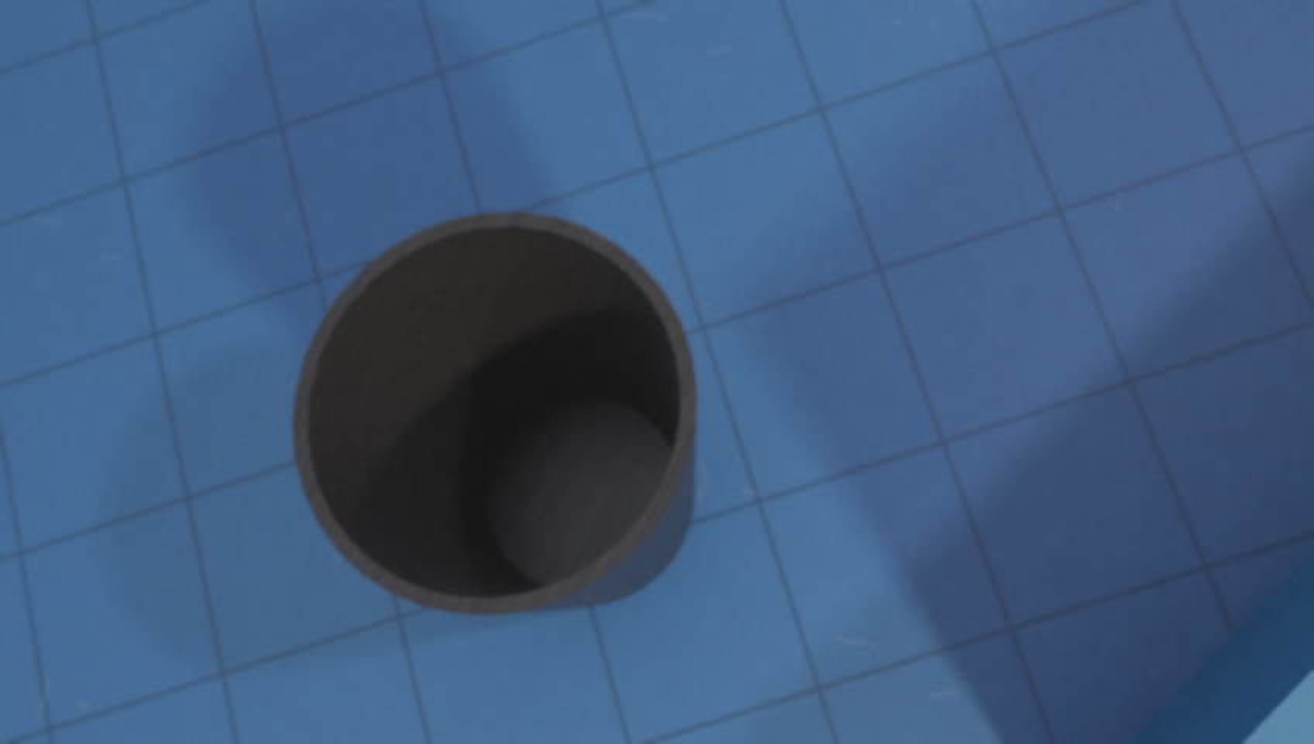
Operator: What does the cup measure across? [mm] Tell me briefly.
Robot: Maybe 76 mm.
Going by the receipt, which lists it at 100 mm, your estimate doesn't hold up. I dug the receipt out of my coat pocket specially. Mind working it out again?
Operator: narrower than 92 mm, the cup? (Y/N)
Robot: N
